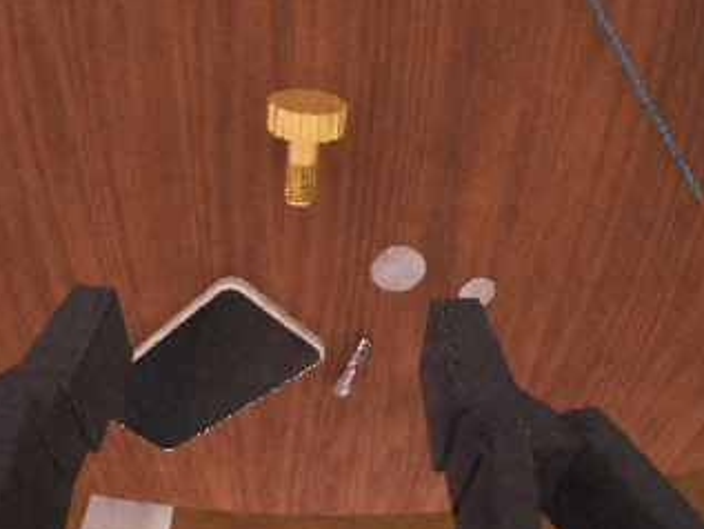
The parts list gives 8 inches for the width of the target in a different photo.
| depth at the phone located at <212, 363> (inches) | 11 |
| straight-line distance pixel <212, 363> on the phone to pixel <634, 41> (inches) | 10 |
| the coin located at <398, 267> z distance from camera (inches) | 10 |
